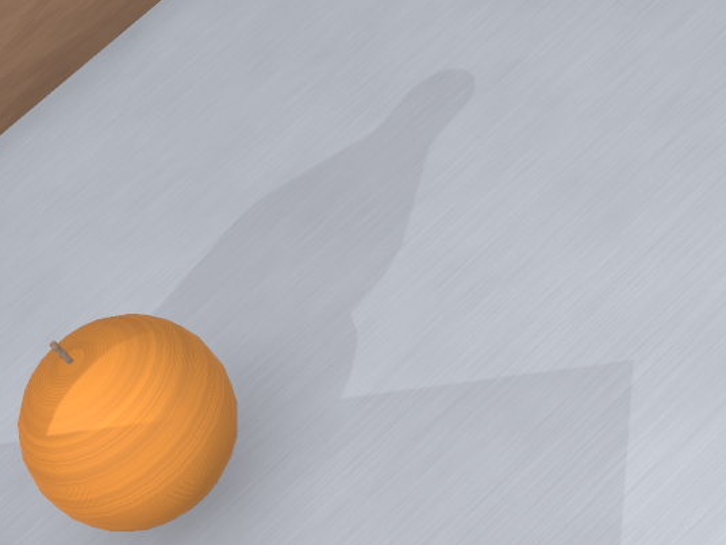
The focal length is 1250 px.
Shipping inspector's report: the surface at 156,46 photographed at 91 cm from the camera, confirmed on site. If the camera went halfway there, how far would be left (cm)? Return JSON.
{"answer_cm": 45.5}
